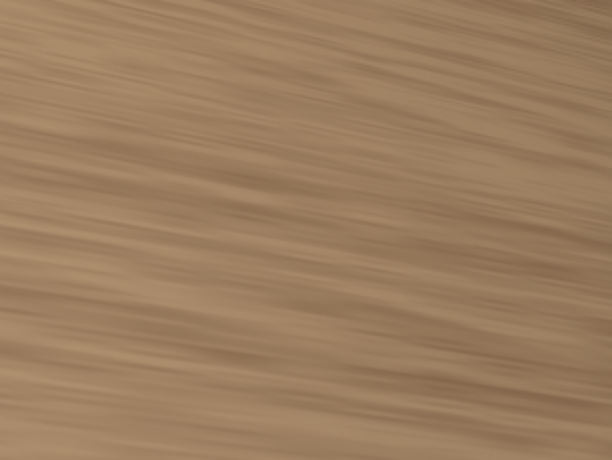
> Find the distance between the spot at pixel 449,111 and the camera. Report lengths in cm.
36.7 cm
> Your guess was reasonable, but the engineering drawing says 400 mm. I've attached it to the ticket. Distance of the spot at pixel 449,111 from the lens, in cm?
40 cm
